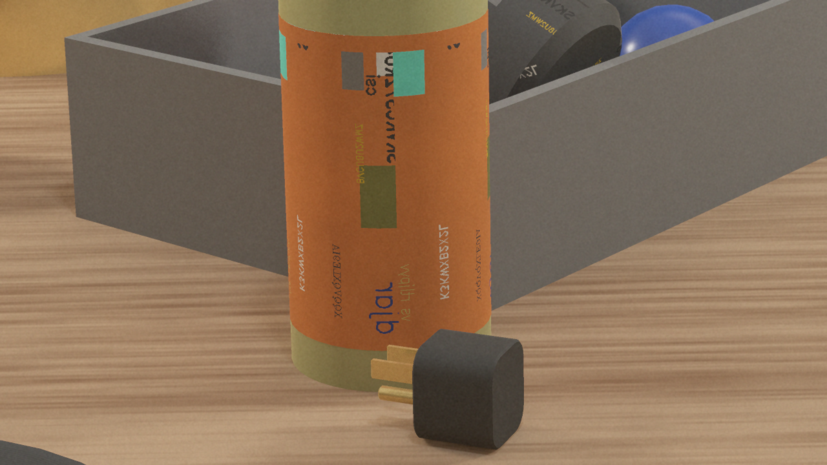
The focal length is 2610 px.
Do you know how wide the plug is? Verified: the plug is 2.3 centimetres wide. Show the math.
Physical span = 2.3 cm, as given
So the width is 2.3 cm.
